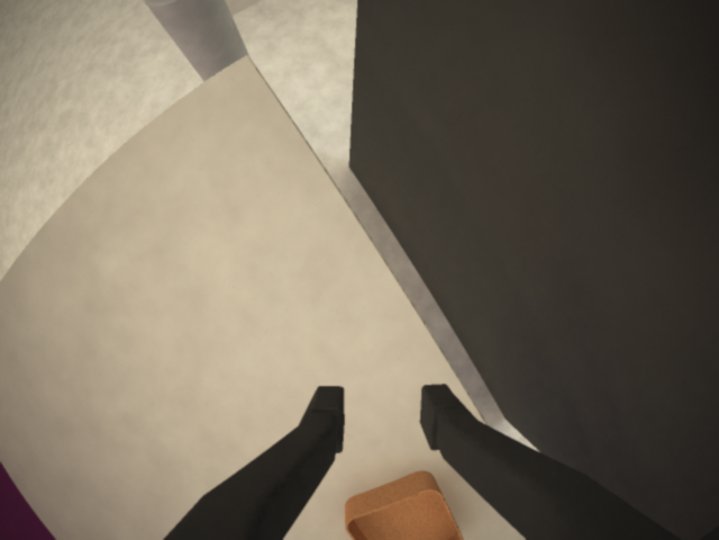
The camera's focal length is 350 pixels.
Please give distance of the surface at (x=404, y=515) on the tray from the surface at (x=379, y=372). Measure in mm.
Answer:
169
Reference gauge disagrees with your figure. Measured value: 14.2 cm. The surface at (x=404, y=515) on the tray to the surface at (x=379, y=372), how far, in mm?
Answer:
142
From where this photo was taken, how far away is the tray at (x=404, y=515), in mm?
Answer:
252
